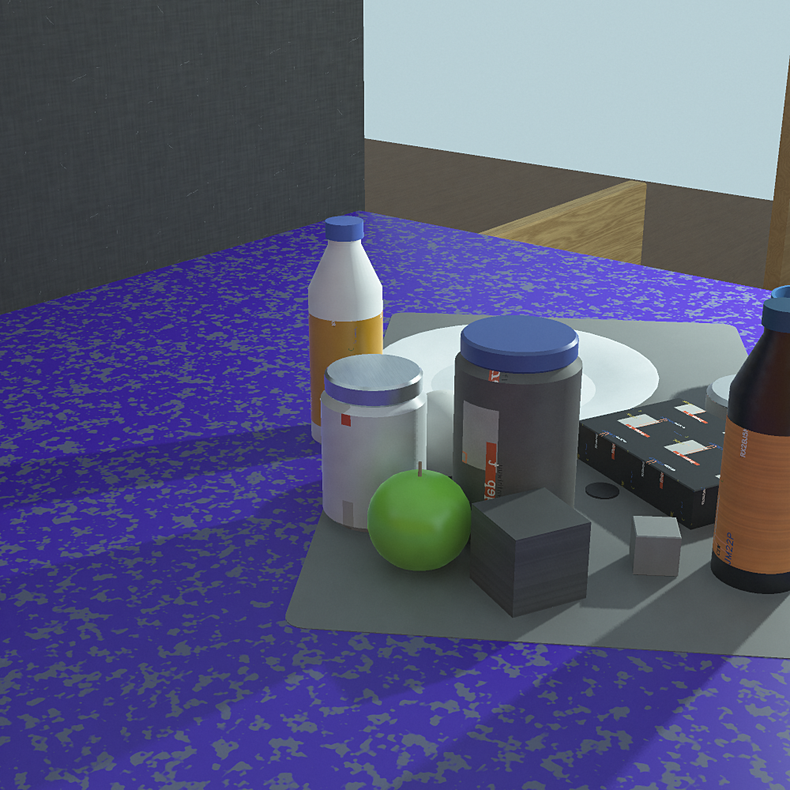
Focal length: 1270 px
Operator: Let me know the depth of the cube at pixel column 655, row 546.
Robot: 831 mm
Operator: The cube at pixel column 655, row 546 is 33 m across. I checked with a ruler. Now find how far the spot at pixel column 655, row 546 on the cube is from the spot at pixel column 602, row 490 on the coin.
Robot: 125 mm
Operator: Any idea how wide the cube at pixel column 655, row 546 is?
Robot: 33 m can't be right. It looks like about 33 mm.
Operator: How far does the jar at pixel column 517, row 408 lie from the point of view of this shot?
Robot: 817 mm
